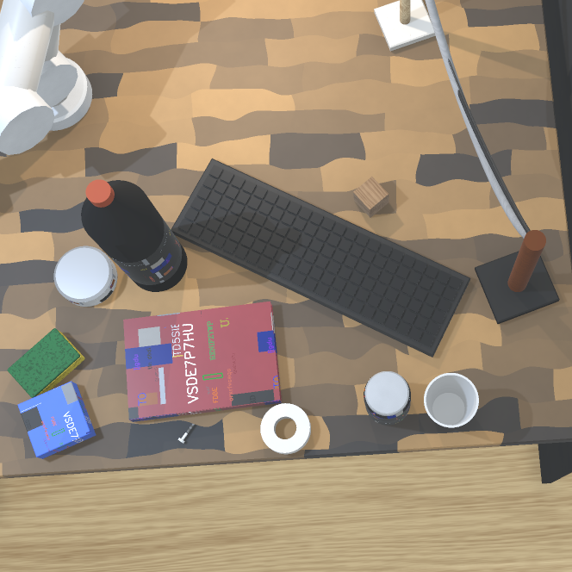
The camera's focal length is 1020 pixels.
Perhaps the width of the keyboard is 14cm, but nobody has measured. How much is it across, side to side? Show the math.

Depth ≈ 151.5 cm
Edges: (301, 295), (338, 217)
Span in pixels = sqrt((338 - 301)^2 + (295 - 217)^2) = 86 px
Physical span = depth * span in pixels / focal length = 151.5 * 86 / 1020 = 12.8 cm
